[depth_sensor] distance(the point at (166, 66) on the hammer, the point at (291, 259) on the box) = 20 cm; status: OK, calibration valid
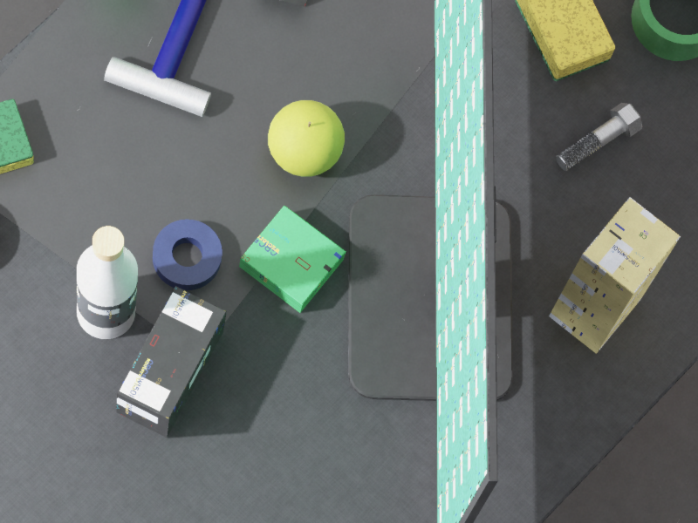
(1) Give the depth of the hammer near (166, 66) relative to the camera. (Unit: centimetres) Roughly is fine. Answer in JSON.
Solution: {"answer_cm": 241}
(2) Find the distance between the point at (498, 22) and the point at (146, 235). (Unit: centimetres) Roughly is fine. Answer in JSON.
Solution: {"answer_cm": 36}
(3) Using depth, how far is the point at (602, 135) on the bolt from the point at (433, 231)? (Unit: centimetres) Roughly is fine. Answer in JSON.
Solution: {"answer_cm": 17}
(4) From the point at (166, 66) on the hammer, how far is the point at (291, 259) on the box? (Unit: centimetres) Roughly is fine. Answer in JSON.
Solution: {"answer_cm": 20}
